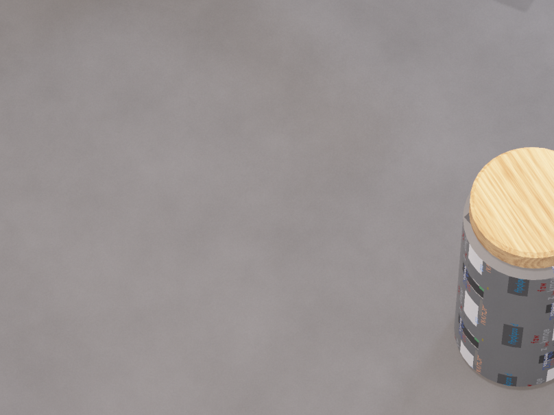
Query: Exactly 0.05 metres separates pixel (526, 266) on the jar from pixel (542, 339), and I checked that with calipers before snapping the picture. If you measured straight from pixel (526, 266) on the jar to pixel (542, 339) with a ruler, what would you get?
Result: 0.05 metres
